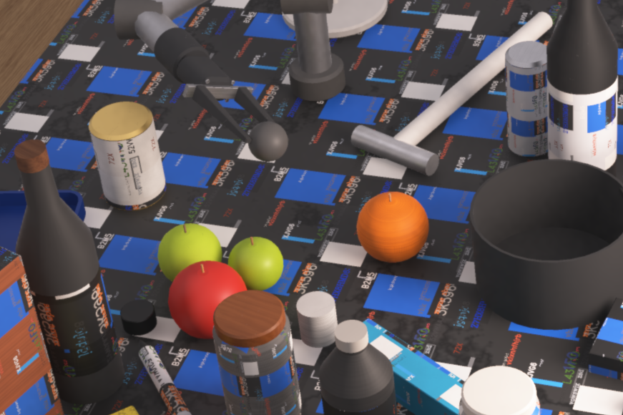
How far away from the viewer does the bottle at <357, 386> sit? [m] 1.54 meters
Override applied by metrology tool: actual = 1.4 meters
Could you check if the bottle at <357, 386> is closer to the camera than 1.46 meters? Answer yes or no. Yes
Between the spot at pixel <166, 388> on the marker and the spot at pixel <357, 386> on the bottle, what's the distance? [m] 0.24 meters
